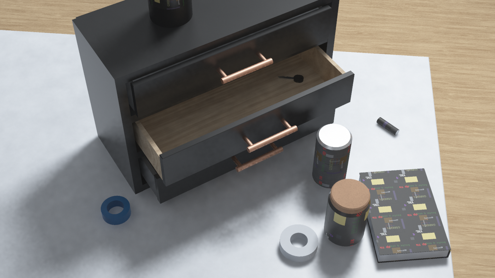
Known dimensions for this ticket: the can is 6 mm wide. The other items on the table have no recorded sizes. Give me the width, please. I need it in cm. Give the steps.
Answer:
6 mm can't be right, so I'll go by the picture.
Depth ≈ 134.7 cm
Edge pixels: (314, 153), (348, 158)
Size in the image = sqrt((348 - 314)^2 + (158 - 153)^2) = 34 px
Focal length ≈ 720 px
Actual size = depth * size in the image / focal length = 134.7 * 34 / 720 = 6.4 cm
